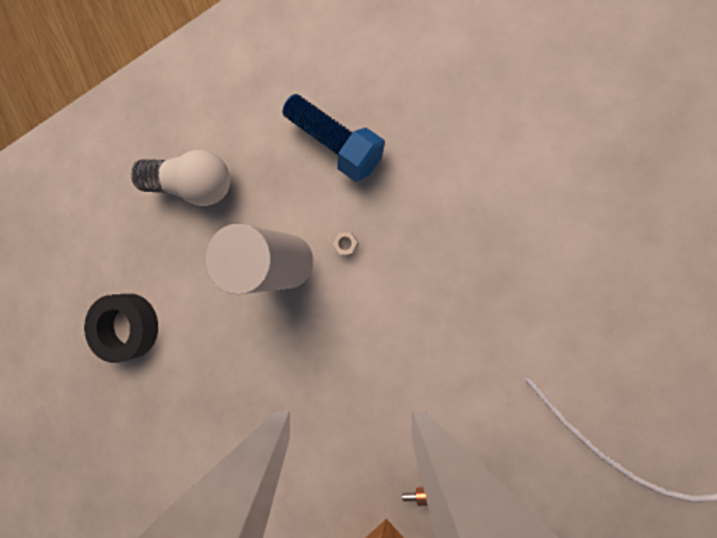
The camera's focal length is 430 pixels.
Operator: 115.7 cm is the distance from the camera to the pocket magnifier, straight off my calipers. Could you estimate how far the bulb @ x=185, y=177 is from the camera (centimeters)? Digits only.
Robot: 31.1
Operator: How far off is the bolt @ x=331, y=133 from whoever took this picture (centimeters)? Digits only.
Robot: 30.6
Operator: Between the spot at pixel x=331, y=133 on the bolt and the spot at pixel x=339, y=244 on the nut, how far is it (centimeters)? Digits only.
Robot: 8
